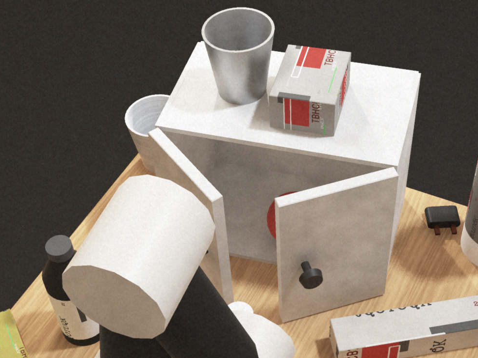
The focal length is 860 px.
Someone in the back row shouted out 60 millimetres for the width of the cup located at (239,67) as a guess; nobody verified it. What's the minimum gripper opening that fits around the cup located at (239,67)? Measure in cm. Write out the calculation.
Distance from the camera ≈ 96.8 cm
Edges: (206, 51), (270, 60)
Size in the image = sqrt((270 - 206)^2 + (60 - 51)^2) = 65 px
Physical size = distance from the camera * size in the image / focal length = 96.8 * 65 / 860 = 7.3 cm
